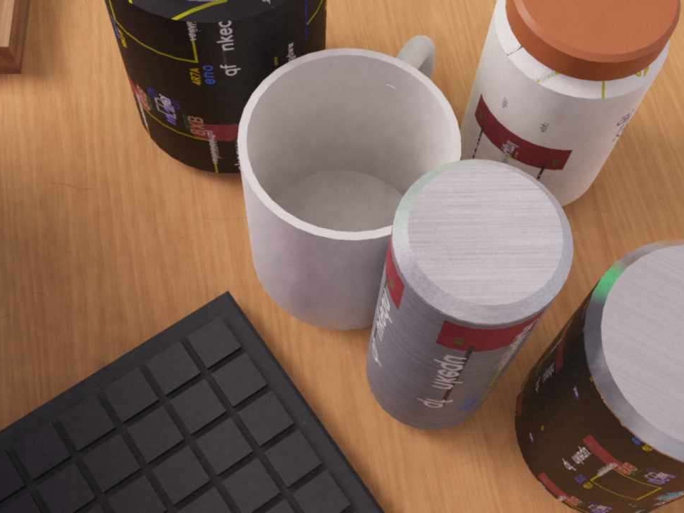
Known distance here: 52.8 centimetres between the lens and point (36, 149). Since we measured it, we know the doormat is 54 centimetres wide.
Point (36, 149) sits 52.8 centimetres from the camera.
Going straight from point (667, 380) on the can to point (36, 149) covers 37.4 centimetres.
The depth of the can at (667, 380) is 33.7 centimetres.
